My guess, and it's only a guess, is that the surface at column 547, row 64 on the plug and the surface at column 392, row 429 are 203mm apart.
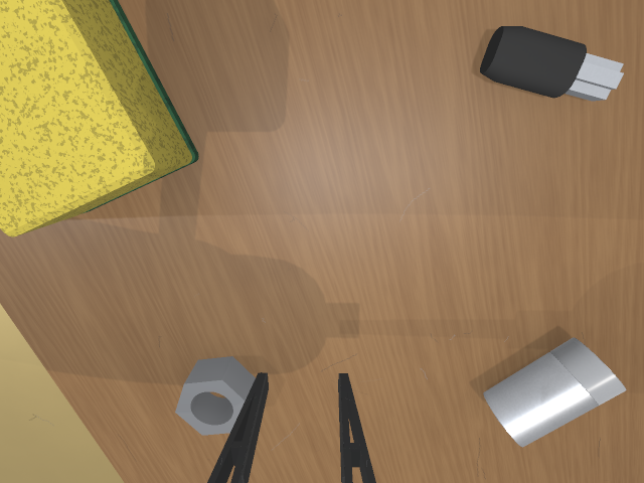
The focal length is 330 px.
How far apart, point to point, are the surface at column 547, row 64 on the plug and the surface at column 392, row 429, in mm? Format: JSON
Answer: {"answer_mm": 181}
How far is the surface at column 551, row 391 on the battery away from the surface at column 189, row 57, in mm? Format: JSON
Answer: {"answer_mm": 202}
